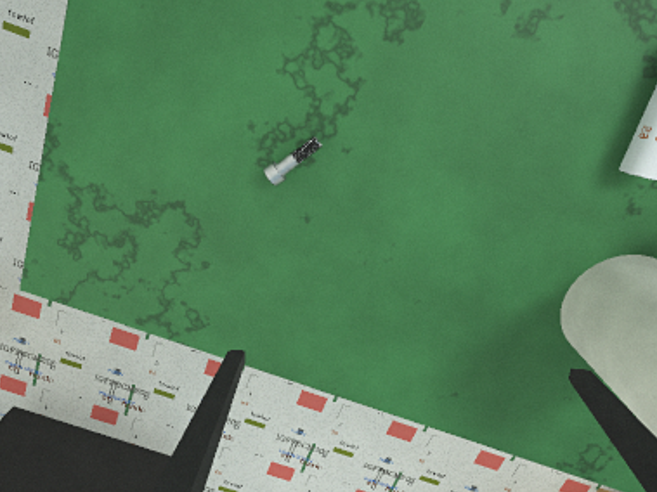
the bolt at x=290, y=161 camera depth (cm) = 23.4
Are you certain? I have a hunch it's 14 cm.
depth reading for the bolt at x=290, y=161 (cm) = 23.4
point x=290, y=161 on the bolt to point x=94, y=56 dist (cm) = 11.6
